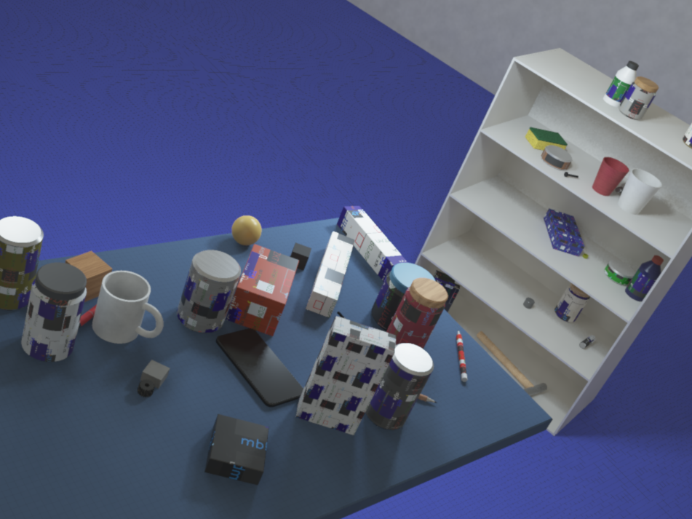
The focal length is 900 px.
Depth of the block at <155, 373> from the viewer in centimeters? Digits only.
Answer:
125
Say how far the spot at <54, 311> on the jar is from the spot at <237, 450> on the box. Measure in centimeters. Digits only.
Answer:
30
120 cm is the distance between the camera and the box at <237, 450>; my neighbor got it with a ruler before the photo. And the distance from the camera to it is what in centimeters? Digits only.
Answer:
120
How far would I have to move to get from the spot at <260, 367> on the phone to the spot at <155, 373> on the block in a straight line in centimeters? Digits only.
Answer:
17
